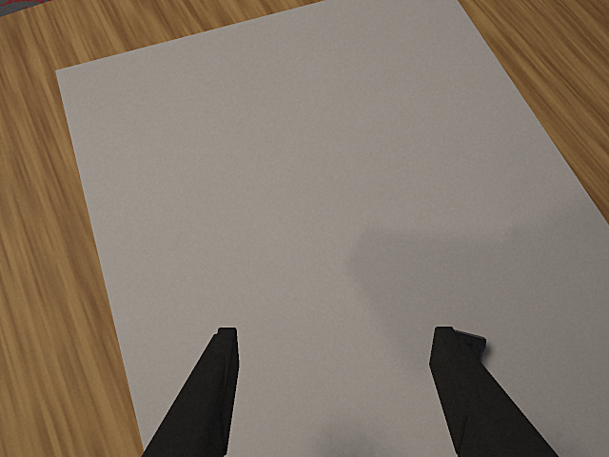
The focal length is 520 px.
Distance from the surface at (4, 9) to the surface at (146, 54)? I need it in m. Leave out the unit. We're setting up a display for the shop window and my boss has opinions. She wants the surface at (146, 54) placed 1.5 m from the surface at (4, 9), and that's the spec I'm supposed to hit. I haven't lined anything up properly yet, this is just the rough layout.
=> 1.202
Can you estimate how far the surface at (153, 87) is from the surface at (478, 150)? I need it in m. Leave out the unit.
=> 0.165
